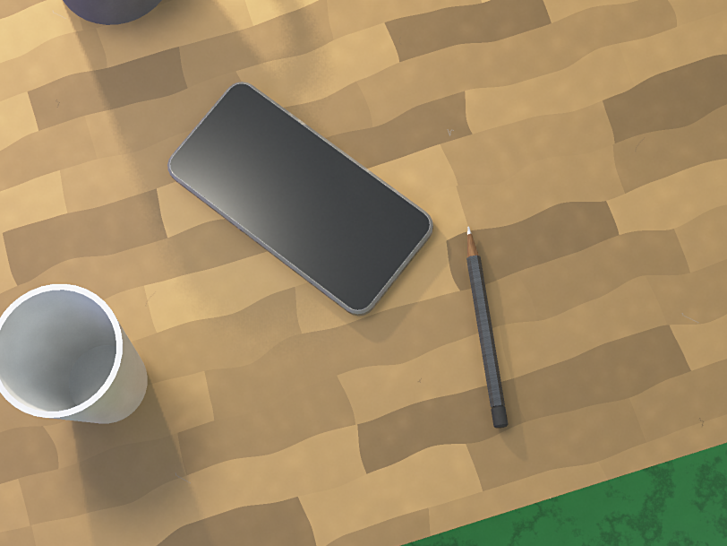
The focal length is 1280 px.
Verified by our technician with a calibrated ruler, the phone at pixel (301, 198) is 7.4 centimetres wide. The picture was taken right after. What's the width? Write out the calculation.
Real size = 7.4 cm (as stated)
So the width is 7.4 cm.
